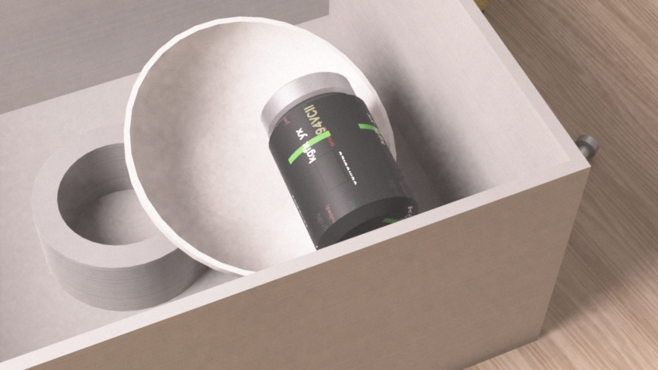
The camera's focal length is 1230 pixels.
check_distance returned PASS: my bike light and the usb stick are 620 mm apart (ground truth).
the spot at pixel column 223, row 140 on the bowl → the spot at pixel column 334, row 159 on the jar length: 112 mm
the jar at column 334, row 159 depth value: 650 mm
